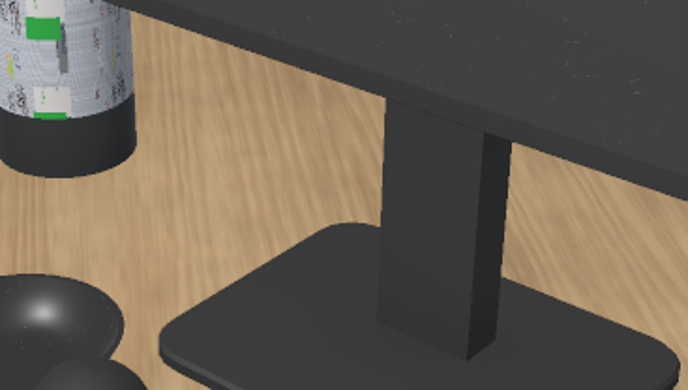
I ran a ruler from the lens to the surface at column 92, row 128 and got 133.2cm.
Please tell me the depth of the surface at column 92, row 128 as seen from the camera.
133.2cm.
